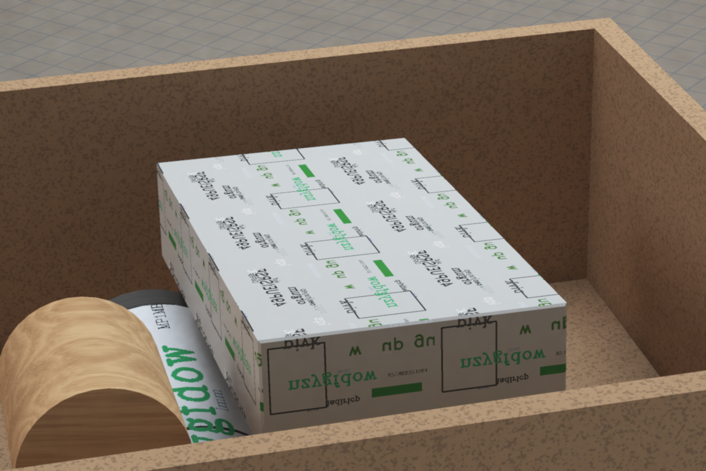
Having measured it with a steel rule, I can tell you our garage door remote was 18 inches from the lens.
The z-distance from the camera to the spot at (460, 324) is 25 inches.
